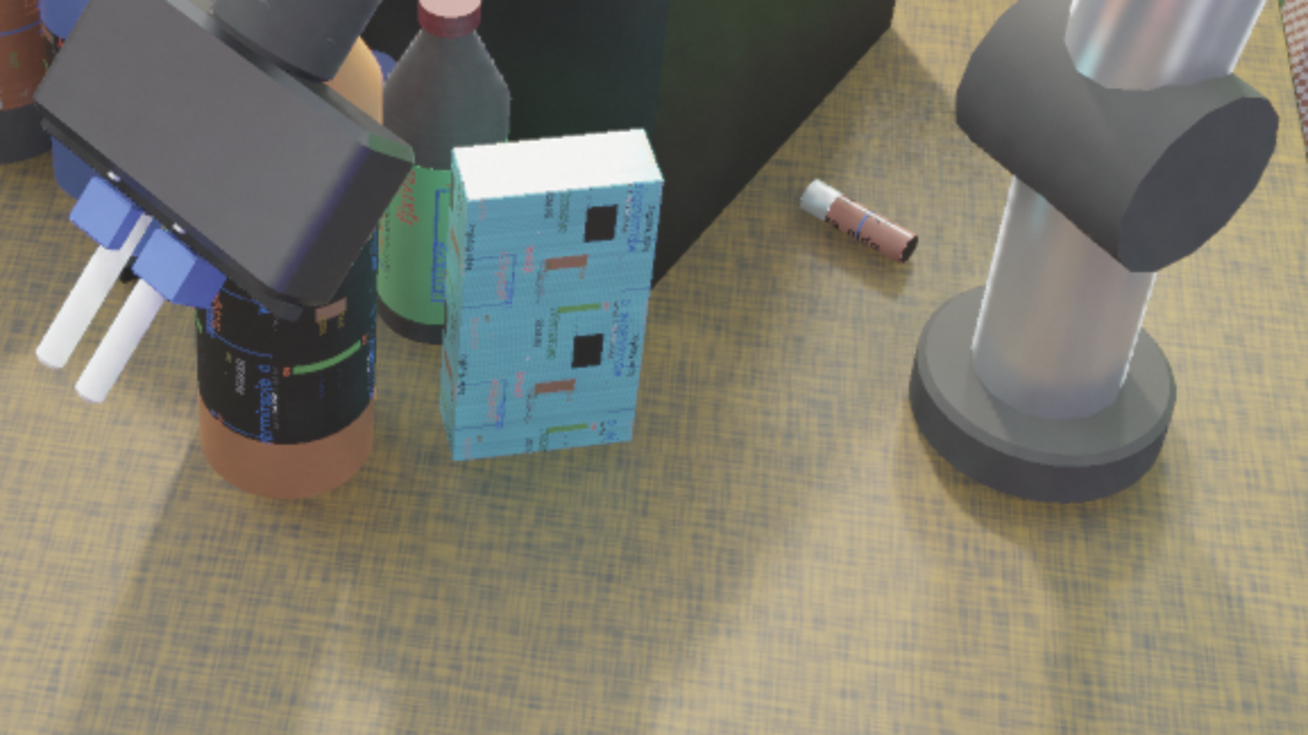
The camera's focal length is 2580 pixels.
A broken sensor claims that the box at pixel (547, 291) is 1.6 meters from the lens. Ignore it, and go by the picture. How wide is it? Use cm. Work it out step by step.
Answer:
Distance ~ 122.3 cm
Edges: (445, 289), (646, 299)
Apparent size = sqrt((646 - 445)**2 + (299 - 289)**2) = 201 px
Physical size = distance * apparent size / focal length = 122.3 * 201 / 2580 = 9.5 cm
